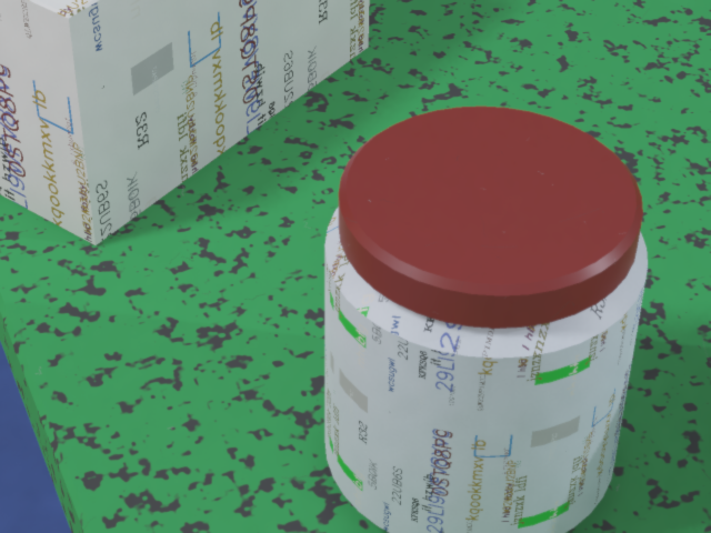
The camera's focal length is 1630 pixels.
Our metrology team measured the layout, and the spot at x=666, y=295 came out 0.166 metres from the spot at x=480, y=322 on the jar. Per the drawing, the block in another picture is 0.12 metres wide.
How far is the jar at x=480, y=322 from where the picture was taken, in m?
0.411 metres
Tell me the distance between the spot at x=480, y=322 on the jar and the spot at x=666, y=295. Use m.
0.166 metres
